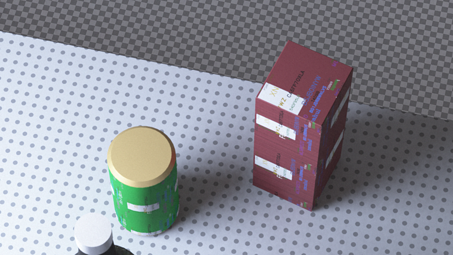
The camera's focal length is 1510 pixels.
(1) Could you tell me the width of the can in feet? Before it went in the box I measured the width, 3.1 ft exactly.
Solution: I think there's been a mix-up: it looks like 0.2 ft, not 3.1 ft.
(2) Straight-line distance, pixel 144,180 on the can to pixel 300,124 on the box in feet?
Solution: 0.5 ft
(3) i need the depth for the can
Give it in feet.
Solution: 4.7 ft
